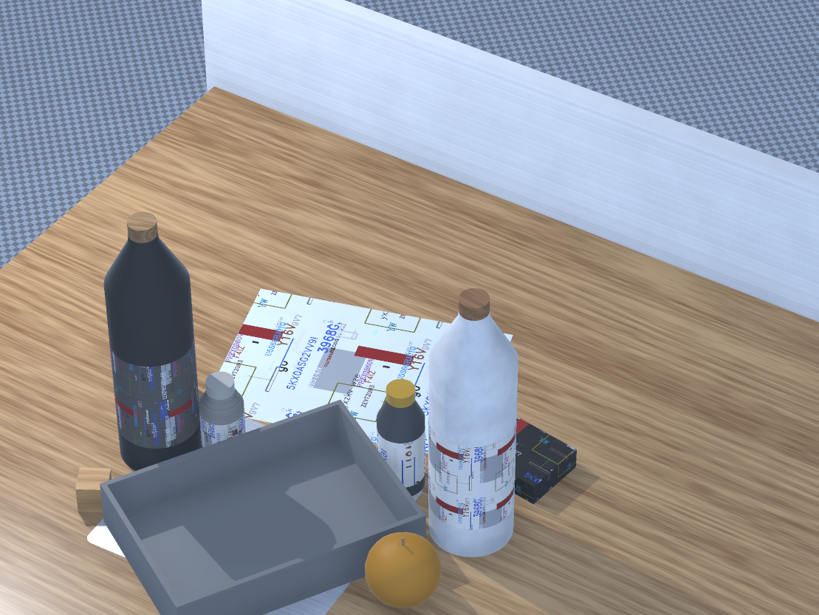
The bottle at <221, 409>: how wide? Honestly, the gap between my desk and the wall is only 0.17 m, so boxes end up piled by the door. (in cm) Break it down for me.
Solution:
Distance from the camera ≈ 293.0 cm
Edge pixels: (199, 410), (244, 407)
Size in pixels = √((244 - 199)² + (410 - 407)²) = 45 px
Focal length ≈ 2790 px
Real size = distance from the camera × size in pixels / focal length = 293.0 × 45 / 2790 = 4.7 cm
